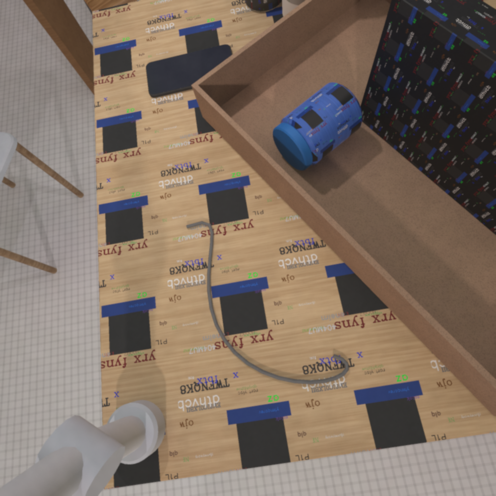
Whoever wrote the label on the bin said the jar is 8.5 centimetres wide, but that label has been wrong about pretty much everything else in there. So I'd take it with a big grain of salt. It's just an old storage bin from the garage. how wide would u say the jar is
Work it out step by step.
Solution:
Depth ≈ 49.4 cm
Edges: (301, 104), (335, 147)
Span in the image = √((335 − 301)² + (147 − 104)²) = 55 px
Focal length ≈ 350 px
Physical span = depth × span in the image ÷ focal length = 49.4 × 55 ÷ 350 = 7.8 cm
